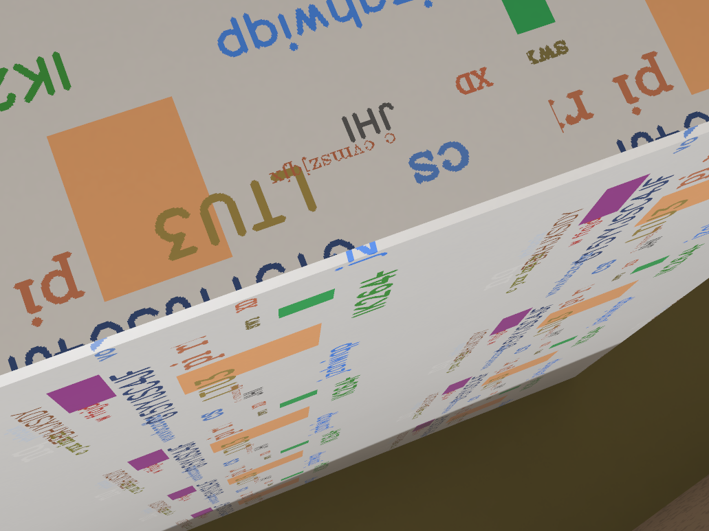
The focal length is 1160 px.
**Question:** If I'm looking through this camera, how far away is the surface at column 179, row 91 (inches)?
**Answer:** ~4.3 in

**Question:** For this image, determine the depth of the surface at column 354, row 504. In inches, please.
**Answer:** ~12.7 in

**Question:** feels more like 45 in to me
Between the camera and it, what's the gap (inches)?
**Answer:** ~12.7 in

